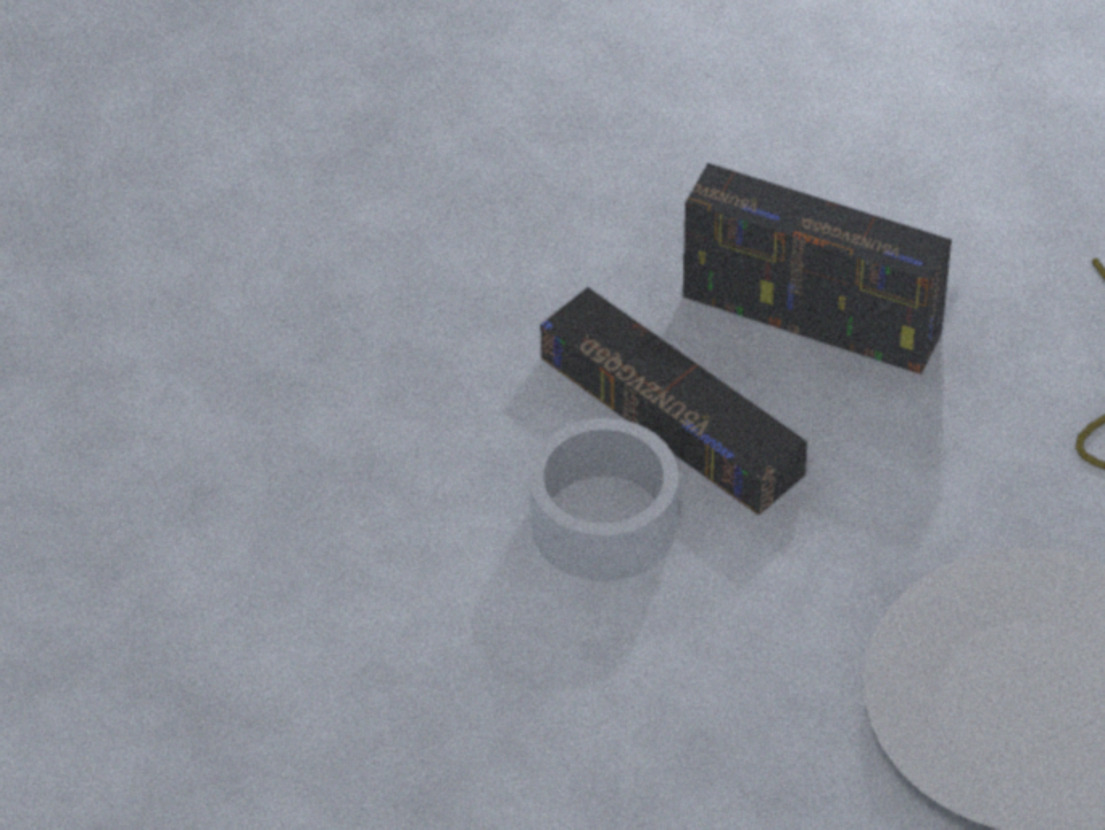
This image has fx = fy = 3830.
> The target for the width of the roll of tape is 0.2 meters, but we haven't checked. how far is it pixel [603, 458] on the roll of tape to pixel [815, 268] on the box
~0.19 meters
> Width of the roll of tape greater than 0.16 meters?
Nope
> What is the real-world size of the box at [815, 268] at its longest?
~0.18 meters
